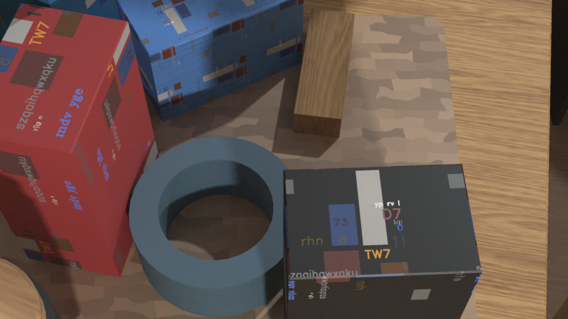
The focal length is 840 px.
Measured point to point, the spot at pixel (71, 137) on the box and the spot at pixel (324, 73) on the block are 25 cm apart.
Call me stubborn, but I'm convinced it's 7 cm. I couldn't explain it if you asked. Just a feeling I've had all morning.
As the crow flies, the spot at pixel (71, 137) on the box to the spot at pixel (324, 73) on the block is 25 cm.
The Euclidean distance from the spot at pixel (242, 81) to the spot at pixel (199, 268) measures 18 cm.
